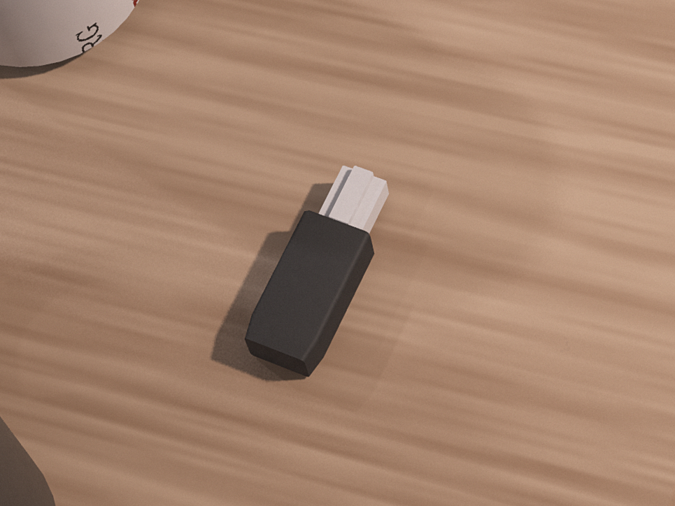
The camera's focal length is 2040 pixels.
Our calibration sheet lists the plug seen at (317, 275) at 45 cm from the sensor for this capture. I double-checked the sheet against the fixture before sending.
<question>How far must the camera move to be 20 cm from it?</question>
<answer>25 cm.</answer>
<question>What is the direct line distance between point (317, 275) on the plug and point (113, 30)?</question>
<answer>9 cm.</answer>
